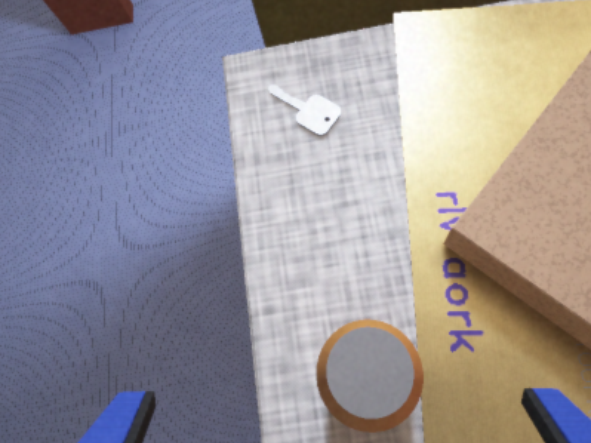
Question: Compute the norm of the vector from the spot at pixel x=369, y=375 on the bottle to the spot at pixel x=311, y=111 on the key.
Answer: about 190 millimeters

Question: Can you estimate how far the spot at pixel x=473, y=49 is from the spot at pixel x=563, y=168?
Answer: about 109 millimeters

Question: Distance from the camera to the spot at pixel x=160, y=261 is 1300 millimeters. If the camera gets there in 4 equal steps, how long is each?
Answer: 325 millimeters

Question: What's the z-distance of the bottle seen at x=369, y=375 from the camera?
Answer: about 179 millimeters

